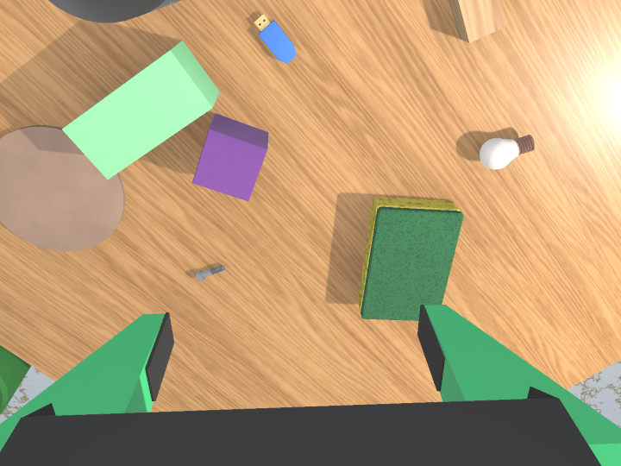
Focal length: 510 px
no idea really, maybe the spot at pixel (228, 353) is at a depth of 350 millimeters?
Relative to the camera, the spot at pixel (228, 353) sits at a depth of 445 millimeters.
